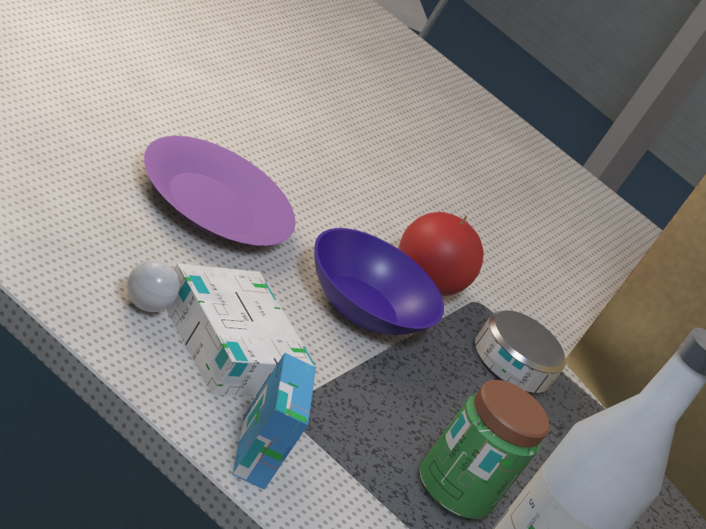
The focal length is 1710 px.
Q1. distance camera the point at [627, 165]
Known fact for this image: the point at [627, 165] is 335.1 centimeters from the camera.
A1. 335.1 centimeters.

